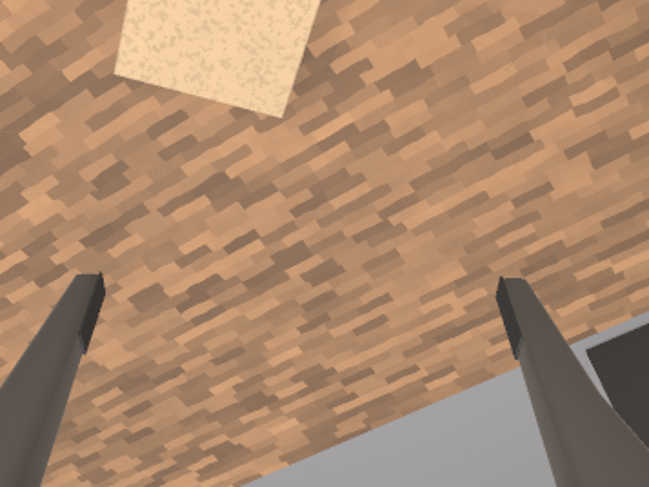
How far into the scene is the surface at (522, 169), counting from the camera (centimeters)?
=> 47.7
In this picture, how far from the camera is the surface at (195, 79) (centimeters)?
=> 37.6
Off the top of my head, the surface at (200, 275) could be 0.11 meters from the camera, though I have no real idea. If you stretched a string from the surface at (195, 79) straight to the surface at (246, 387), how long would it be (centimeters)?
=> 29
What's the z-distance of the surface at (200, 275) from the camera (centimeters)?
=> 51.6
